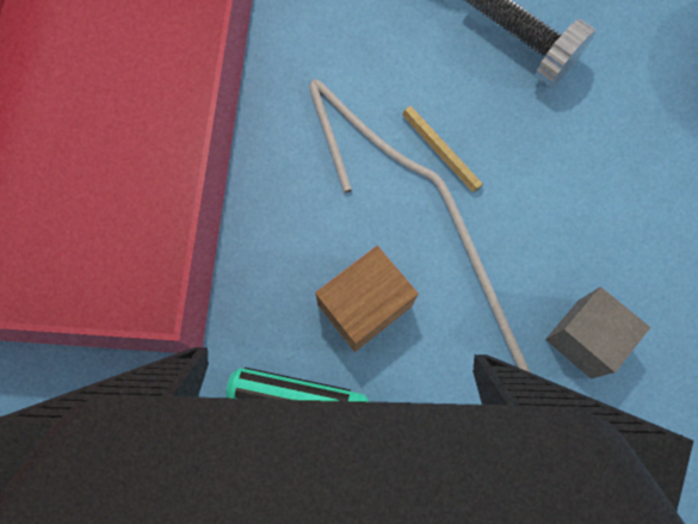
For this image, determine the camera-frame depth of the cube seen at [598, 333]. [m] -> It's 0.283 m away.
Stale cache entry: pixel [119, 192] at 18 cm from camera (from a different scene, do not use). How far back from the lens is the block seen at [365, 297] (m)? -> It's roughly 0.287 m from the lens.
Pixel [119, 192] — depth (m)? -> Maybe 0.33 m.
